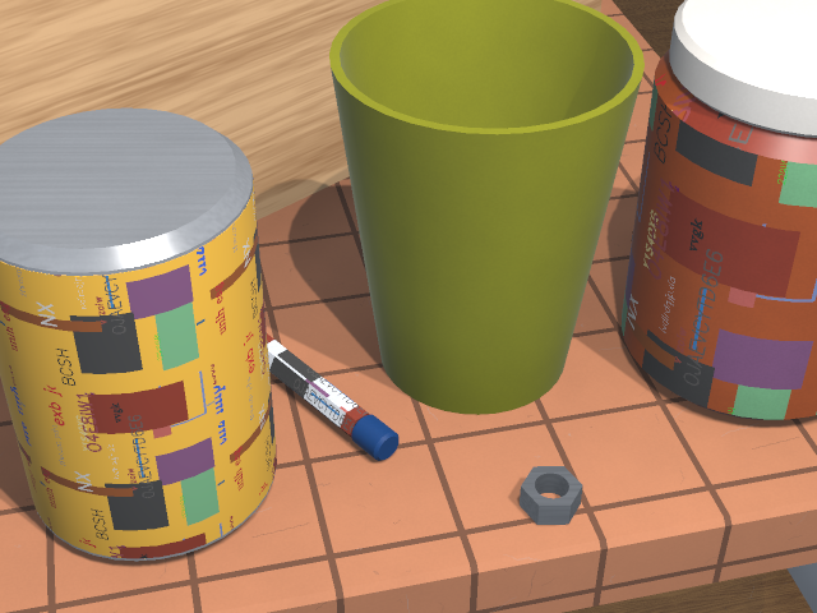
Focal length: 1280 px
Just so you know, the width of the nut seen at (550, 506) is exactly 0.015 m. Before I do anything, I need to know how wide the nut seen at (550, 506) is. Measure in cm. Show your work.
Actual span = 1.5 cm (your figure)
There's nothing to calculate: the width is 1.5 cm.
